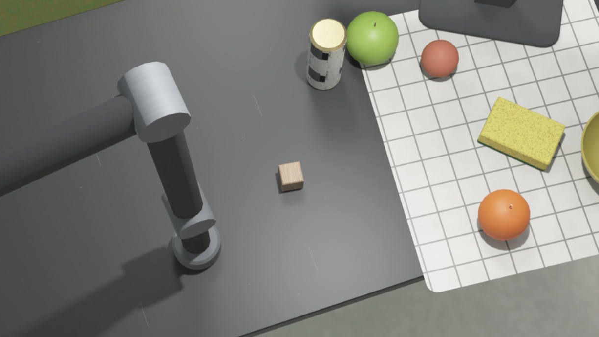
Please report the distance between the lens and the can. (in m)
1.36 meters
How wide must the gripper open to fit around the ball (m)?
0.06 meters
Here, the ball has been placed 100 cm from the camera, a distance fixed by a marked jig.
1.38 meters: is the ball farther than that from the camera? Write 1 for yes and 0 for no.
0
